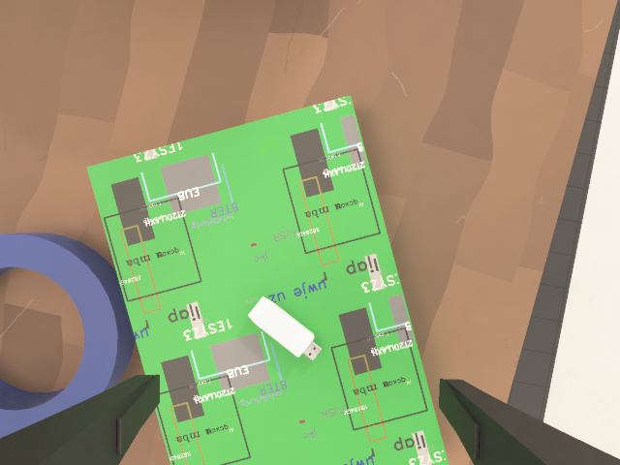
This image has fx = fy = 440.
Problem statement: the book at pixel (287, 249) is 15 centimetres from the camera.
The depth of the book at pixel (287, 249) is 15 centimetres.
